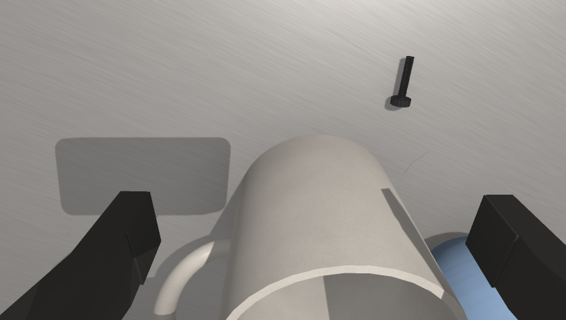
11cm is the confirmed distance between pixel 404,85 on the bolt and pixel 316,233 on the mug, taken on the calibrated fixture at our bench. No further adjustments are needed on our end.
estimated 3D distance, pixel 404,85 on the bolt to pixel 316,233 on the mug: 11cm.
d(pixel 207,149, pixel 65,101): 8.6cm.
